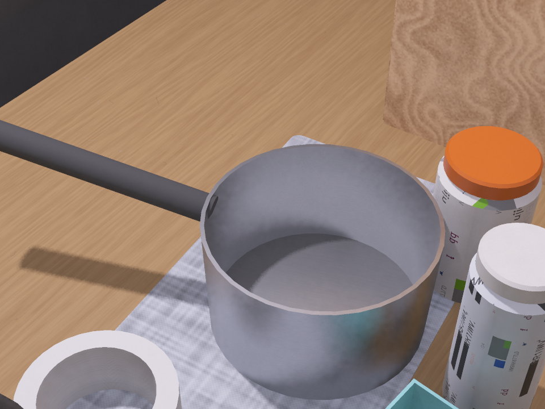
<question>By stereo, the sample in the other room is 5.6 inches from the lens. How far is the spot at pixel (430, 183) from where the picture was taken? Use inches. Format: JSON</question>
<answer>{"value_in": 30.6}</answer>
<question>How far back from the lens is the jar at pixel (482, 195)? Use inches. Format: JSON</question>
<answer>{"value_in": 23.4}</answer>
